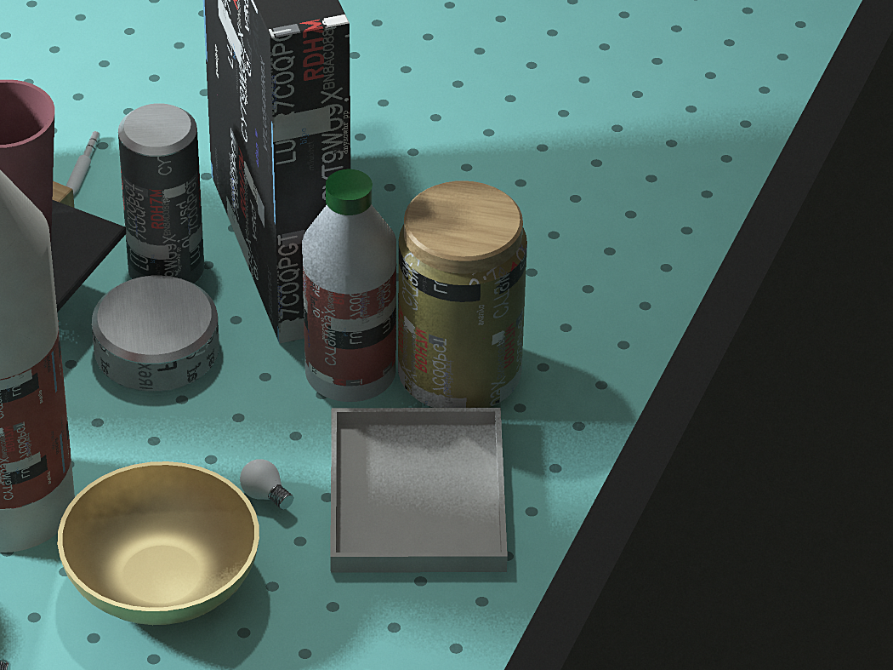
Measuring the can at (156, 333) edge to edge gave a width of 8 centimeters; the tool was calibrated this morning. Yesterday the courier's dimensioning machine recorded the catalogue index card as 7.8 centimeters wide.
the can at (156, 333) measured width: 8 centimeters.
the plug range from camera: 222 centimeters.
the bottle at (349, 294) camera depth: 200 centimeters.
